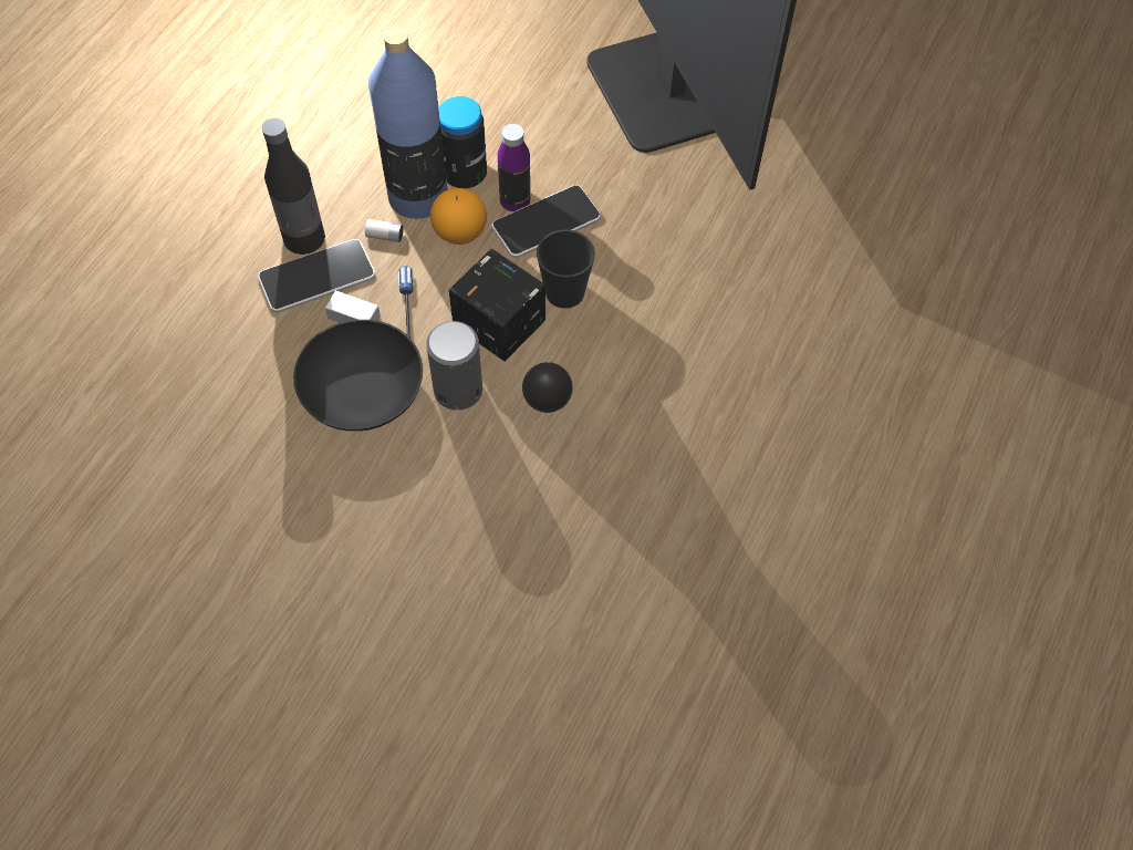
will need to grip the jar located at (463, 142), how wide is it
I'd estimate 0.06 m.
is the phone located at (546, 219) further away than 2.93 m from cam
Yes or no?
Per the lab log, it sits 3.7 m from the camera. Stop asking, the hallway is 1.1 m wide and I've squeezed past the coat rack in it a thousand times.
Yes.
